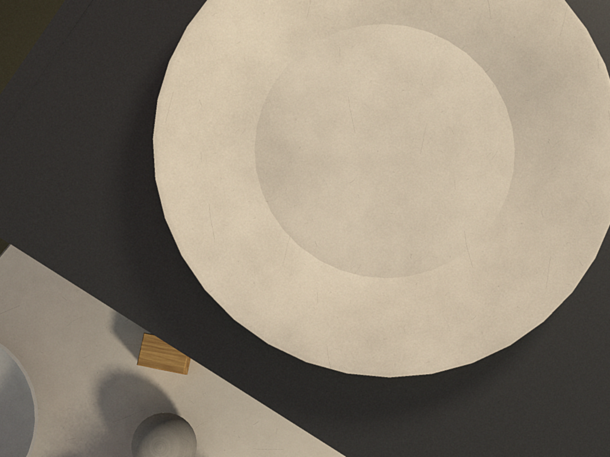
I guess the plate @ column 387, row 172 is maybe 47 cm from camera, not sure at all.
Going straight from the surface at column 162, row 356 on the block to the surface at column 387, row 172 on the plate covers 43 cm.
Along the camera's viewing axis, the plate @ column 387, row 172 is 53 cm out.
